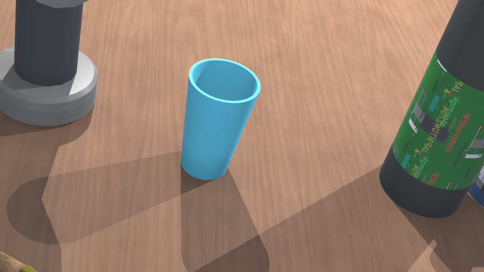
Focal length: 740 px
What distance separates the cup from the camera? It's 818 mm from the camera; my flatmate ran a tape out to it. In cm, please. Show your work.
Depth ≈ 81.8 cm (from the question)
So the depth is 81.8 cm.
